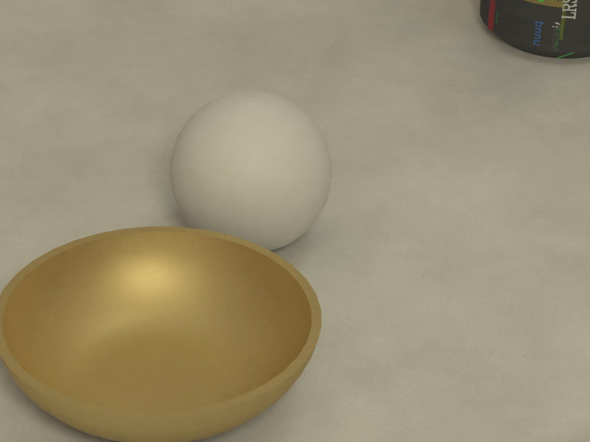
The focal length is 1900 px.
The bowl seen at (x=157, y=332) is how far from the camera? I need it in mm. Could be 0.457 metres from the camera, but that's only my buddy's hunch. Roughly 600 mm from the viewpoint.
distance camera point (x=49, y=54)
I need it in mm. Roughly 765 mm.
